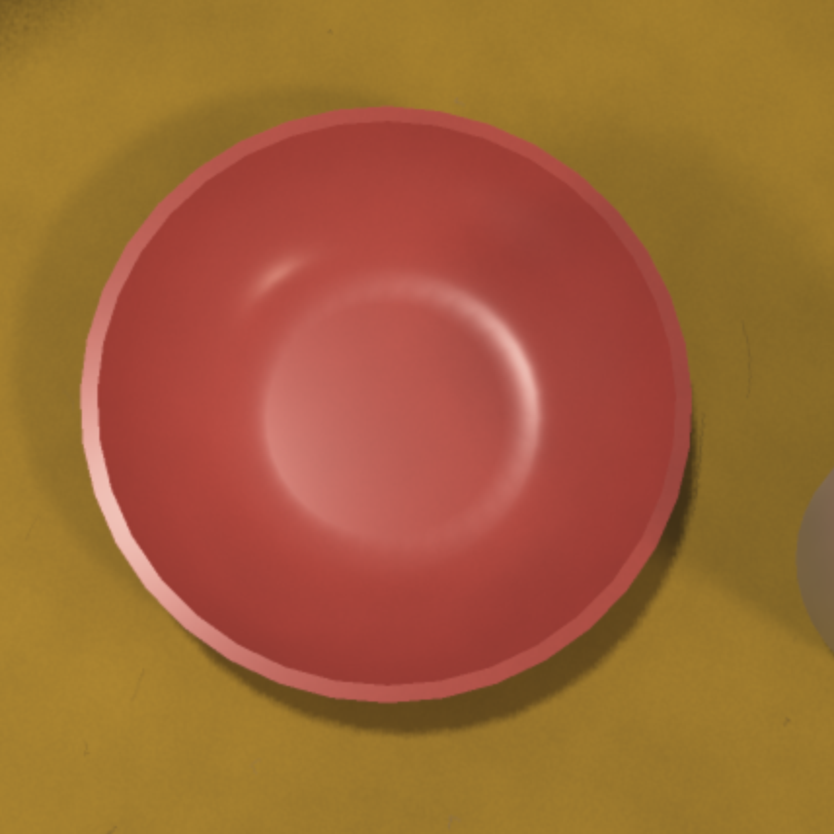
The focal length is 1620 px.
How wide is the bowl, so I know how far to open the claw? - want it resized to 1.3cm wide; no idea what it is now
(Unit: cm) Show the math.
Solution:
Distance from the camera ≈ 29.5 cm
Opposite edges: (82, 405), (690, 405)
Span in pixels = 690 - 82 = 608 px
Physical span = distance from the camera × span in pixels / focal length = 29.5 × 608 / 1620 = 11.1 cm
